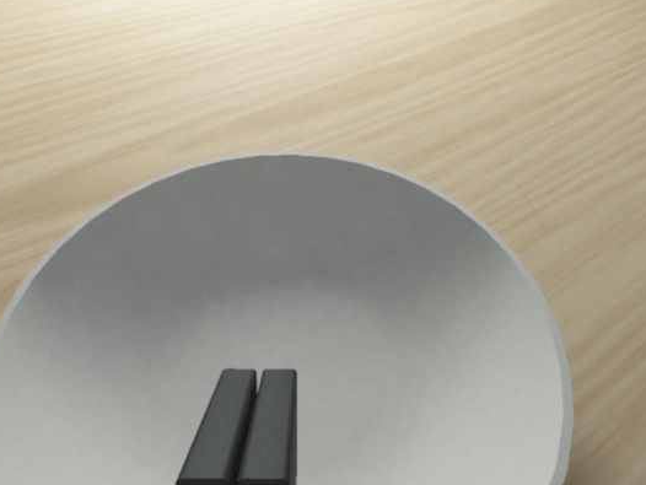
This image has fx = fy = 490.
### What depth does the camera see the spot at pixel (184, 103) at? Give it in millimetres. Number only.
327

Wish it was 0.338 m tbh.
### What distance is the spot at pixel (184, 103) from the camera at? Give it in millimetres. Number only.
327

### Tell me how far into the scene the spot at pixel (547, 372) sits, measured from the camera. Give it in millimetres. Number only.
164

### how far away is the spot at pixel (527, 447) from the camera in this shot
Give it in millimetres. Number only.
152

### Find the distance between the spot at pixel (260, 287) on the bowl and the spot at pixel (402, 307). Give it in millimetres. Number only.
63

